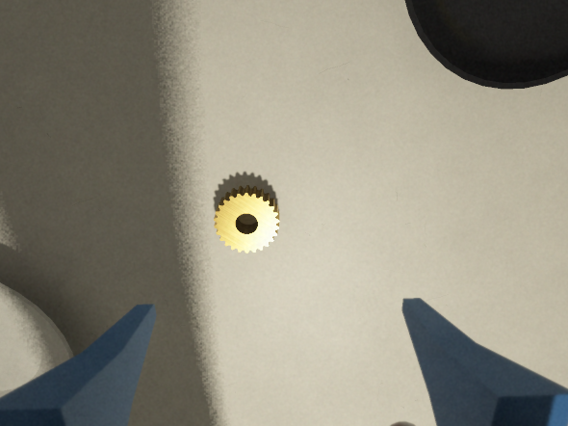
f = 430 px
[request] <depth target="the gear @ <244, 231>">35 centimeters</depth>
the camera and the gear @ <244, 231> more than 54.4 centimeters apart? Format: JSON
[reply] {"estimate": false}
